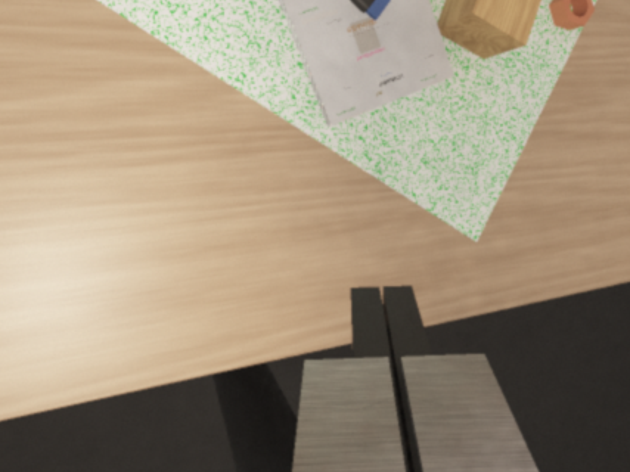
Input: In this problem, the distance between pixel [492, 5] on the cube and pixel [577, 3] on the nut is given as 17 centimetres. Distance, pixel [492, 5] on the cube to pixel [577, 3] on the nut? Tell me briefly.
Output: That's given as 17 centimetres.
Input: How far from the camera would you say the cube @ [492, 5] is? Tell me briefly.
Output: The camera is 41 centimetres from the cube @ [492, 5].
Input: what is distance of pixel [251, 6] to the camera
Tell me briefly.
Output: Depth: 41 centimetres.
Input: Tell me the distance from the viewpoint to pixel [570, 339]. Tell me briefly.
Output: 152 centimetres from the camera.
